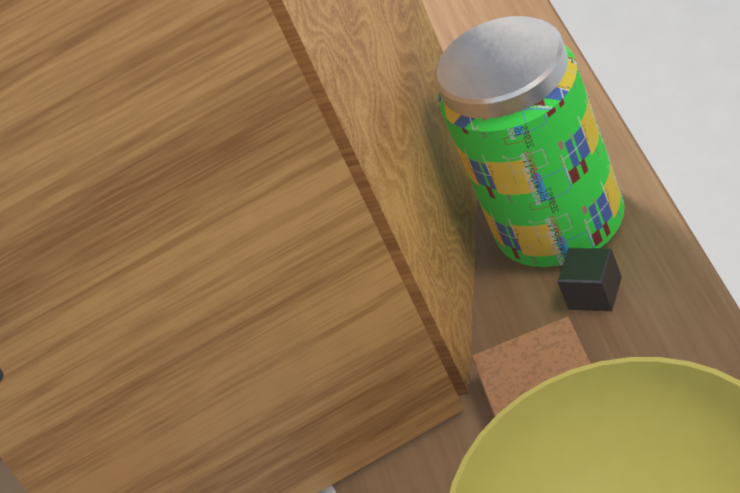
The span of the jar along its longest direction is 14.7 cm.
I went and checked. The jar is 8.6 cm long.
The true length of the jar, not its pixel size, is 8.6 cm.
